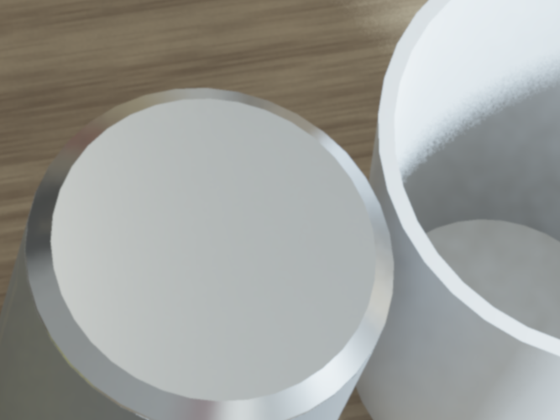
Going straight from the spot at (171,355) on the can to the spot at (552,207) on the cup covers 16.7 centimetres.
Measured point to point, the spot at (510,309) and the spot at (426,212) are 2.7 centimetres apart.
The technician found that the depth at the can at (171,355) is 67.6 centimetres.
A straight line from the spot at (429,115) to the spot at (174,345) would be 11.3 centimetres long.
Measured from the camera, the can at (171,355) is 67.6 centimetres away.
